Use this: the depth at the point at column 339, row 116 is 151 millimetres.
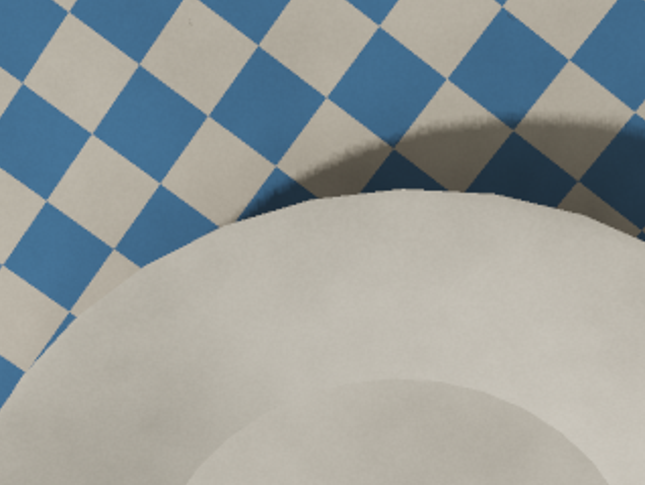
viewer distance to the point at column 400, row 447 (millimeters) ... 159
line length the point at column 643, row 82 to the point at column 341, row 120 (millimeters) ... 52
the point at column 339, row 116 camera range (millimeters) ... 151
